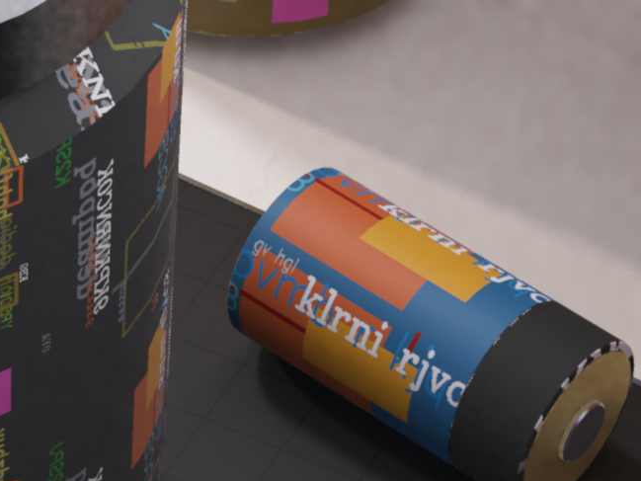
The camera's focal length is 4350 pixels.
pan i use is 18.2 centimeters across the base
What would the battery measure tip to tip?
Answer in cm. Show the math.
Distance from the camera: about 58.4 cm
Endpoints: (251, 232), (604, 444)
Apparent size = sqrt((604 - 251)^2 + (444 - 232)^2) = 412 px
True size = distance from the camera * apparent size / focal length = 58.4 * 412 / 4350 = 5.5 cm
